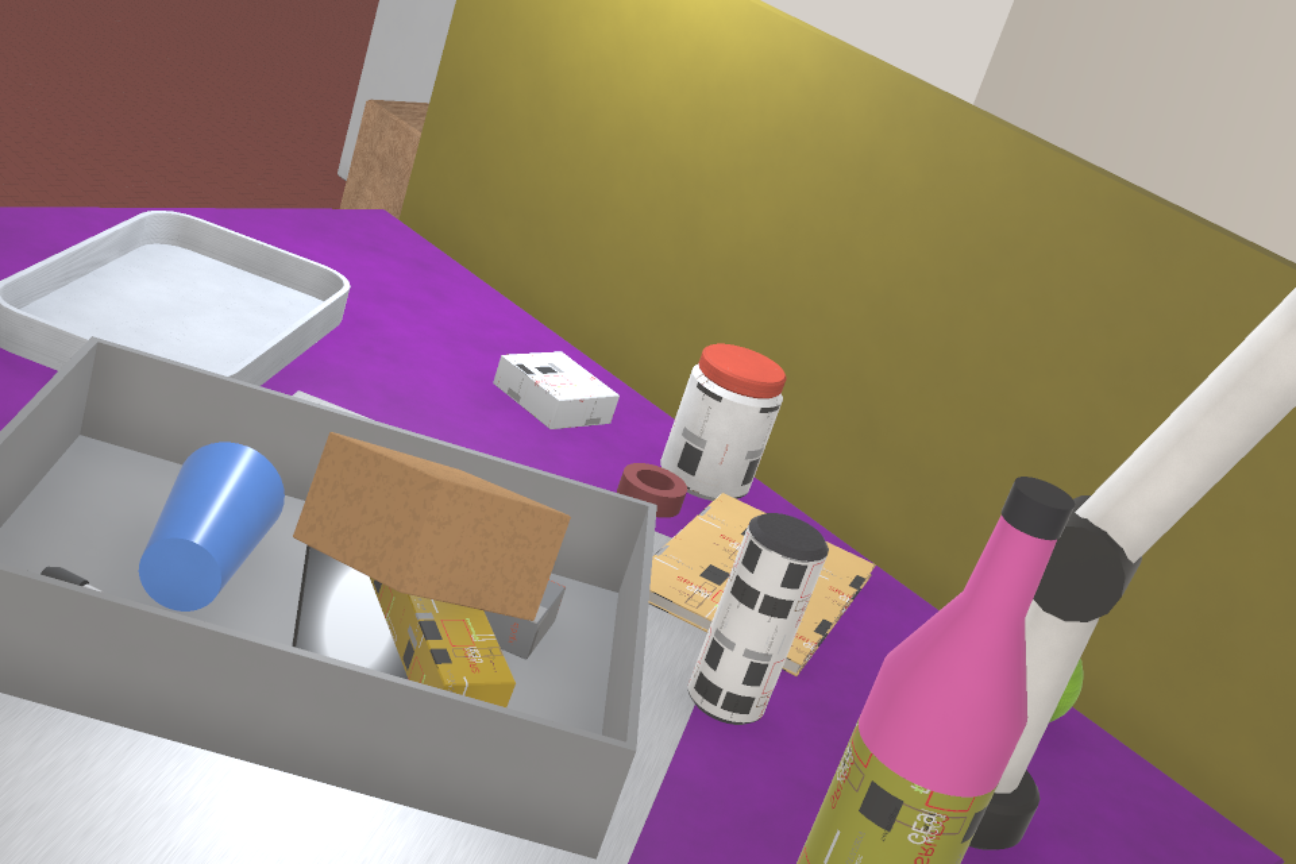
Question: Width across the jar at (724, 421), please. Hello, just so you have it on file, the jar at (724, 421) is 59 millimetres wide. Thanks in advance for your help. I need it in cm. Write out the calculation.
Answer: Actual span ≈ 5.9 cm (from the question)
There's nothing to calculate: the width is 5.9 cm.
